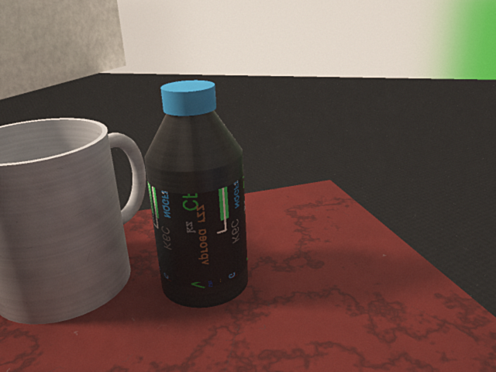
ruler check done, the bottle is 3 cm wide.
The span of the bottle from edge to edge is 3 cm.
